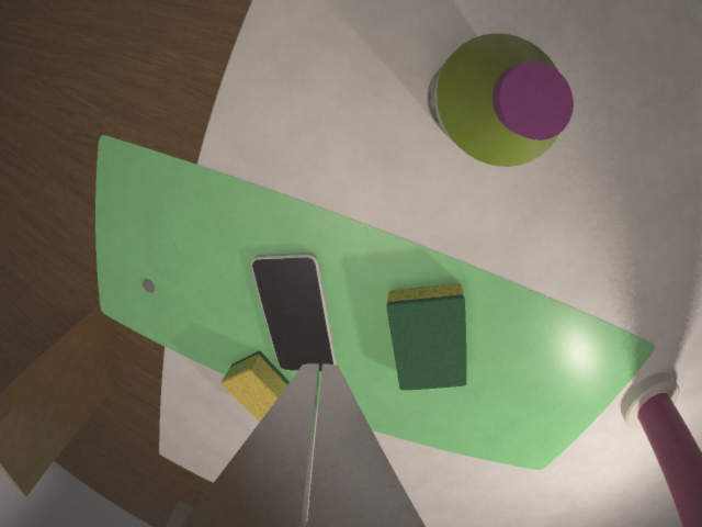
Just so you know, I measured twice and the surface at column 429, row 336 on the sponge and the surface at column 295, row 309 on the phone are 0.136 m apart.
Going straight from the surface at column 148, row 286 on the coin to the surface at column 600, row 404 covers 0.592 m.
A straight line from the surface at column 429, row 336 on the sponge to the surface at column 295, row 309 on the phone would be 0.136 m long.
